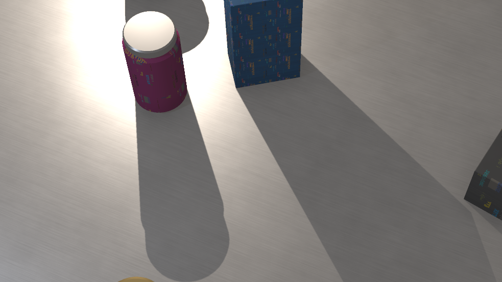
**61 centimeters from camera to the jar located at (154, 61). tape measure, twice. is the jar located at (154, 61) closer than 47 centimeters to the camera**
no

